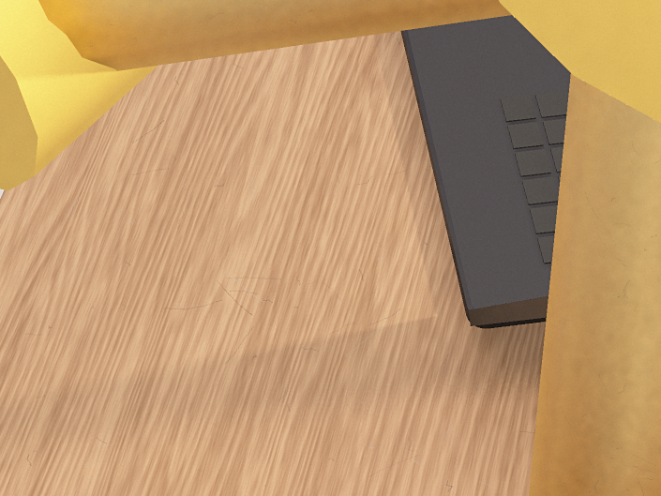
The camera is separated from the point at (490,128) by 40.3 in.
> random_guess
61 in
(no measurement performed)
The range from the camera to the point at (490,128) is 40.3 in.
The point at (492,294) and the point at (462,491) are 4.2 in apart.
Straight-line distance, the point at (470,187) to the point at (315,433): 6.4 in.
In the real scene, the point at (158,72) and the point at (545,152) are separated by 8.6 in, point to point.
